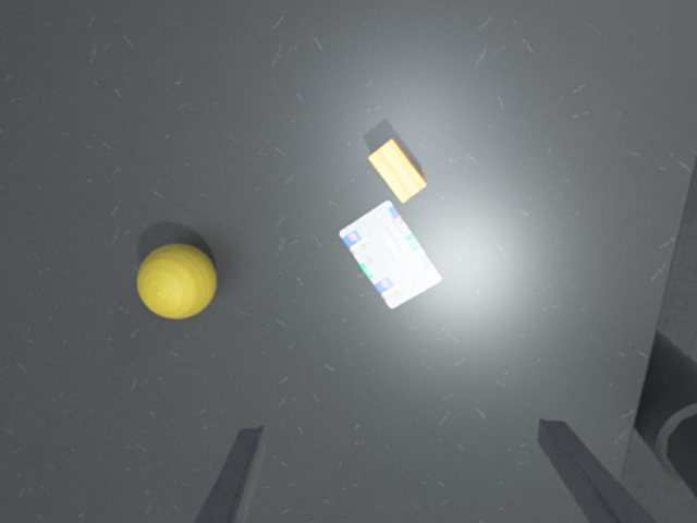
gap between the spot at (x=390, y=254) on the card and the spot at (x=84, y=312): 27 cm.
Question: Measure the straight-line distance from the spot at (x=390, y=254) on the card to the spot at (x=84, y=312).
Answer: 27 cm.

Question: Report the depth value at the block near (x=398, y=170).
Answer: ~31 cm.

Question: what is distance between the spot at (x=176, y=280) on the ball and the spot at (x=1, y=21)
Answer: ~23 cm.

